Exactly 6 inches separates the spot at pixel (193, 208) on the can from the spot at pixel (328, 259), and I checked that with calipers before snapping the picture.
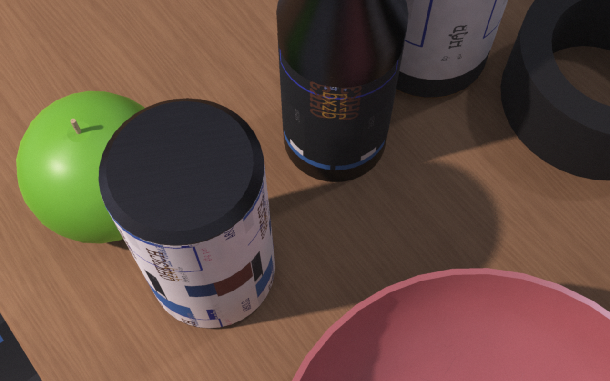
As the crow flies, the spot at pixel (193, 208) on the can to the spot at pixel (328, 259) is 6 inches.
